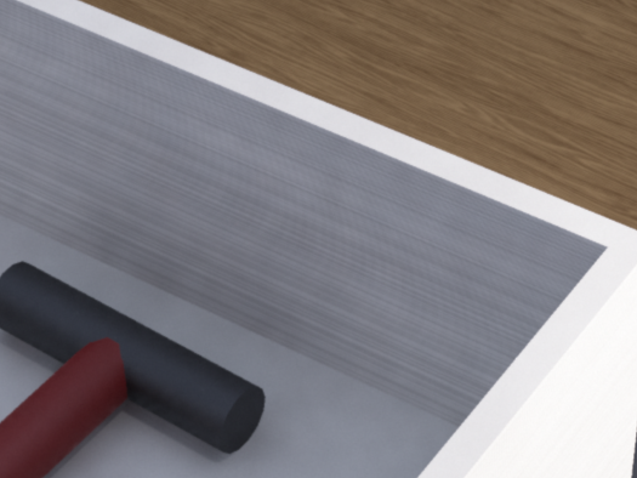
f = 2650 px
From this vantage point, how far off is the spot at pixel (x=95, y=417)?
94.6cm

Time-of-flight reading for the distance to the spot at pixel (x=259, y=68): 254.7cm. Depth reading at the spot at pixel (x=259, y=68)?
254.7cm

